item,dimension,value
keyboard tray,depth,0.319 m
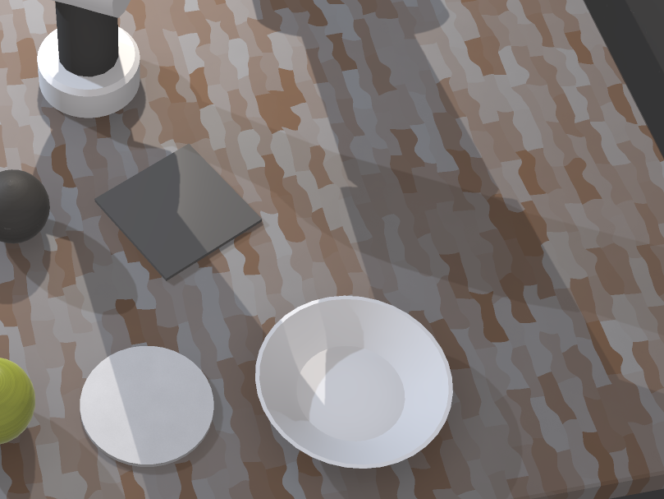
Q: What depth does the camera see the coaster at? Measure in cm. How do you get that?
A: Actual span: about 9.6 cm
Edges: (80, 406), (212, 406)
Span in pixels = 212 - 80 = 132 px
Focal length: about 1480 px
Distance from the camera = focal length * actual span / span in pixels = 1480 * 9.6 / 132 = 107.6 cm
